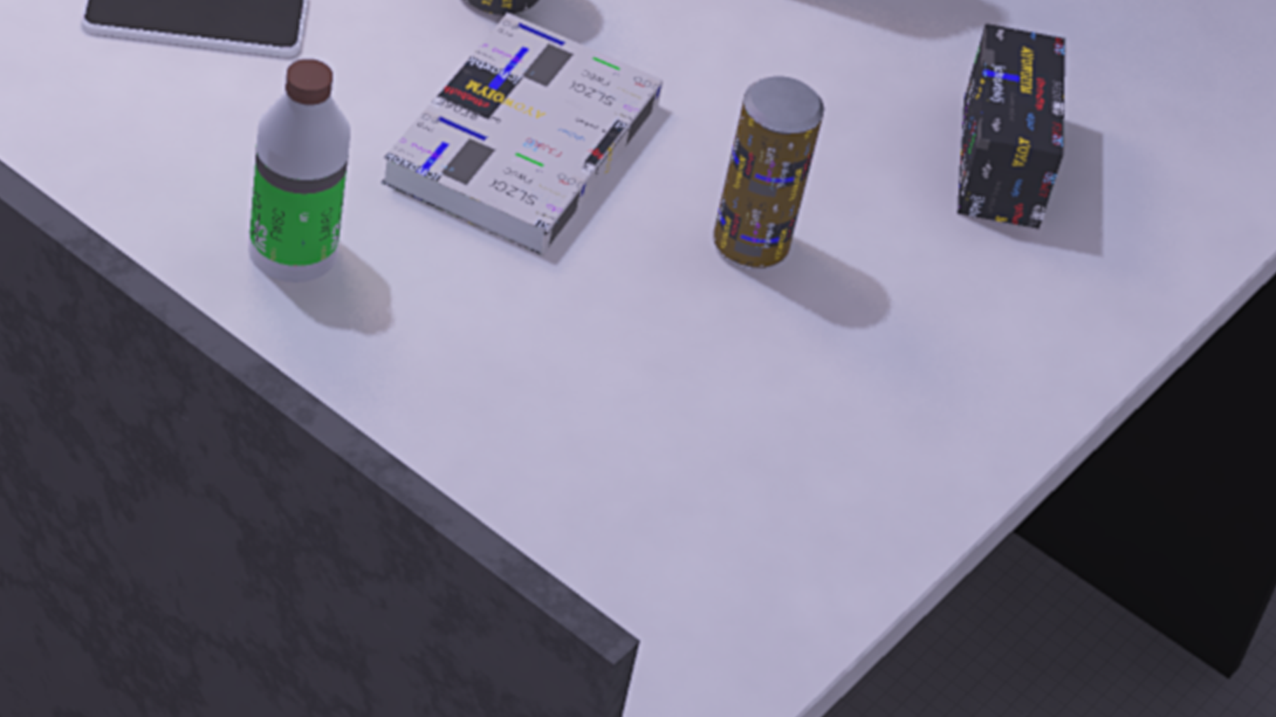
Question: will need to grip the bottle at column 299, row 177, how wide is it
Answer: about 0.06 m

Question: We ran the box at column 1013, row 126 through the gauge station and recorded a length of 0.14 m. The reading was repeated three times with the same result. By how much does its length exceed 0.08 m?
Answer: 0.06 m

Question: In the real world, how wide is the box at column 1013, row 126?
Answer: about 0.07 m

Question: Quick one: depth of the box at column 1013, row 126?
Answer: about 2.05 m

